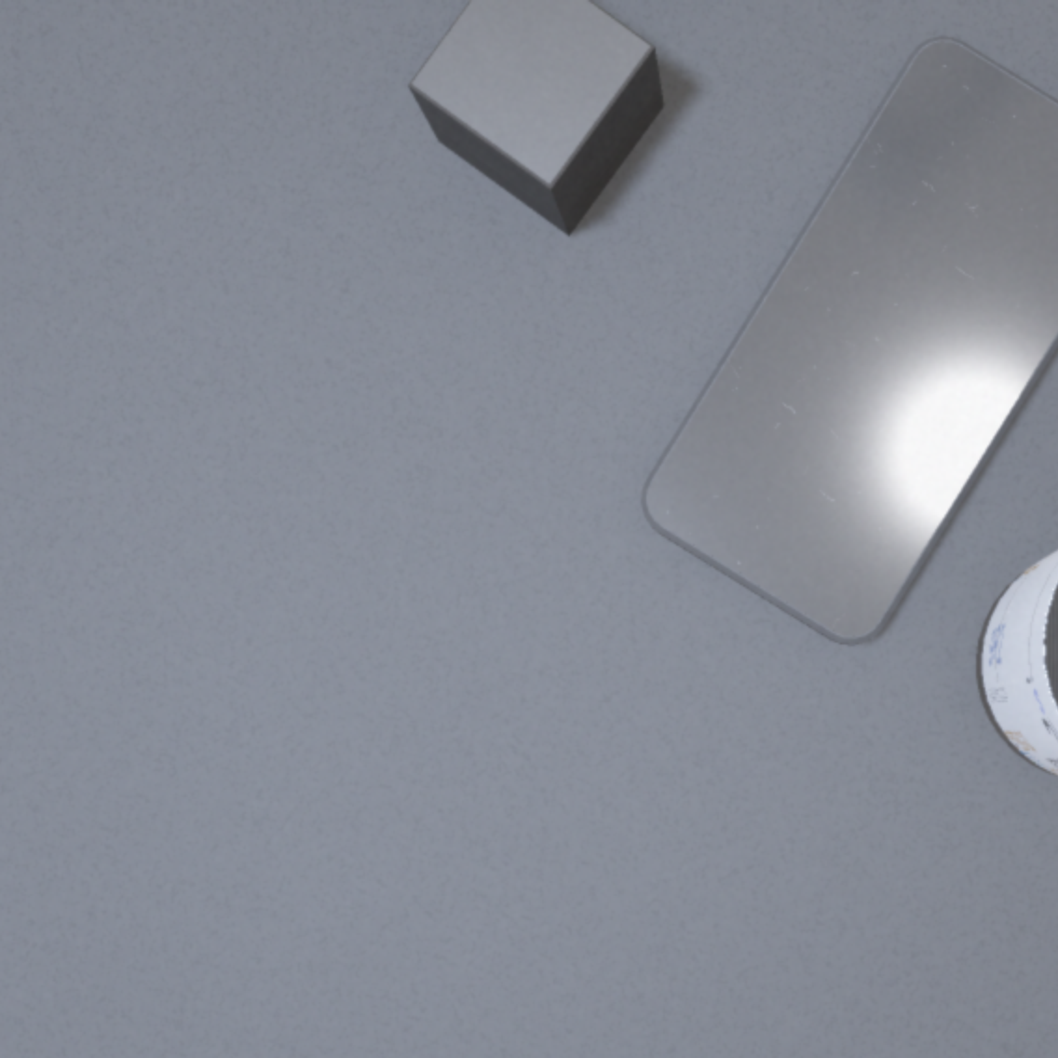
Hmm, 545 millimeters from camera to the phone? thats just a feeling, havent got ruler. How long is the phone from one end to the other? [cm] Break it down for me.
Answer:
Depth ≈ 46.6 cm
Opposite edges: (744, 586), (1048, 95)
Size in the image = √((1048 - 744)² + (586 - 95)²) = 577 px
Focal length ≈ 1770 px
True size = depth × size in the image / focal length = 46.6 × 577 / 1770 = 15.2 cm
